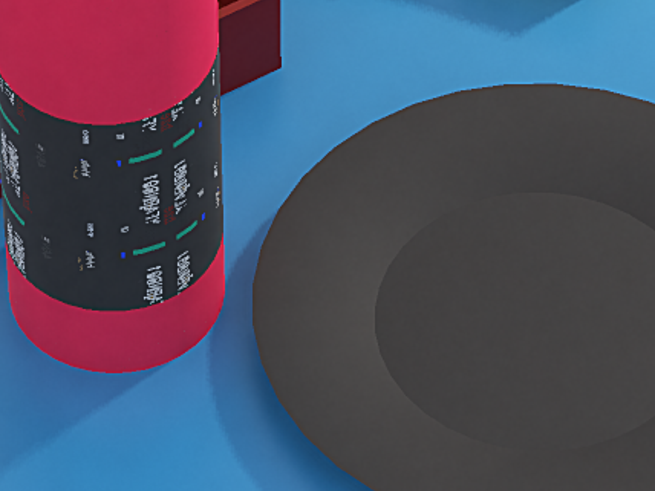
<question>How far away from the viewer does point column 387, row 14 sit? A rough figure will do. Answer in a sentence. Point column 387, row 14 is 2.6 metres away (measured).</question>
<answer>The depth is 2.6 metres.</answer>
